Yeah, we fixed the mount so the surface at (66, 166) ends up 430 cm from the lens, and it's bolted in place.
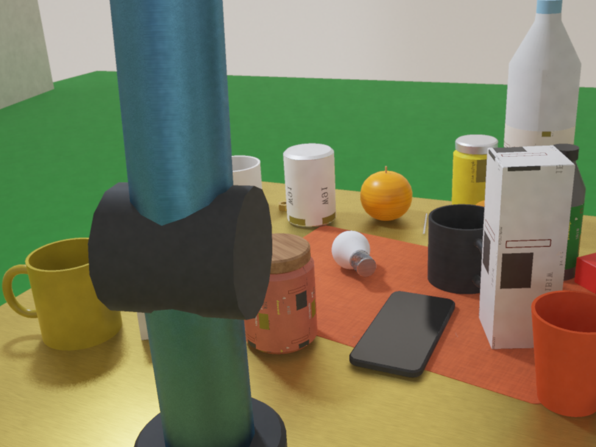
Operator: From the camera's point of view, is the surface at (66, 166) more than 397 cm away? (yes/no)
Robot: yes
